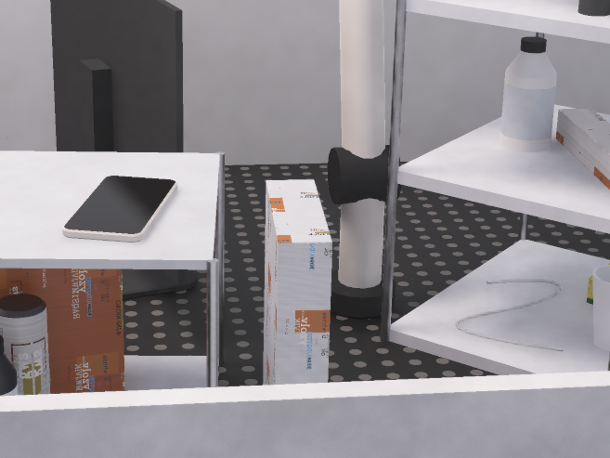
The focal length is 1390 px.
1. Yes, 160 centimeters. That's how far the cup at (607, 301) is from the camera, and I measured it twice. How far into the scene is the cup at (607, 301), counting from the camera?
160 centimeters
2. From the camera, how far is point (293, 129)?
about 227 centimeters
